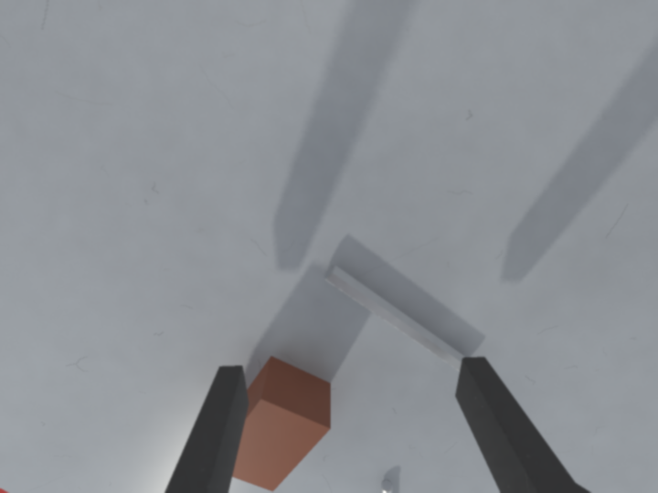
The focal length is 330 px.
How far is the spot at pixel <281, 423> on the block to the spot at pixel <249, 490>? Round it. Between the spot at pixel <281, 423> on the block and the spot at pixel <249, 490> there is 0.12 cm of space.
0.12 cm can't be right. It looks like about 9 cm.
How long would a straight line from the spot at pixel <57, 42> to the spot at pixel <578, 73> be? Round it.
16 cm
